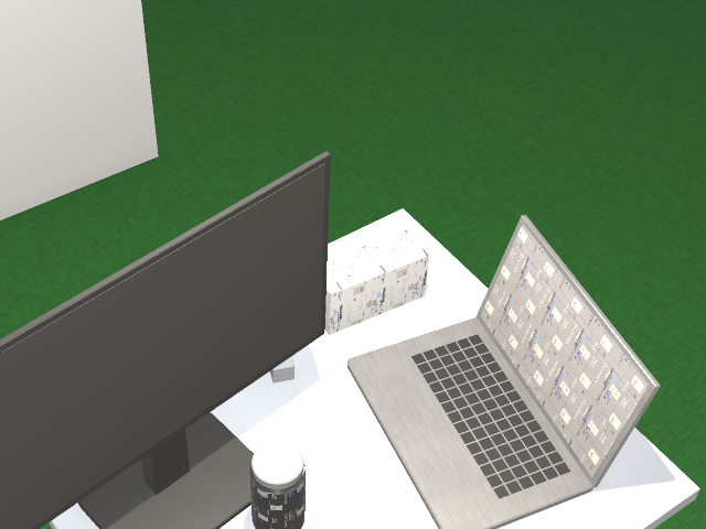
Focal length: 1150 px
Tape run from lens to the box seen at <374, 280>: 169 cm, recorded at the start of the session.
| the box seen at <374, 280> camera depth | 169 cm |
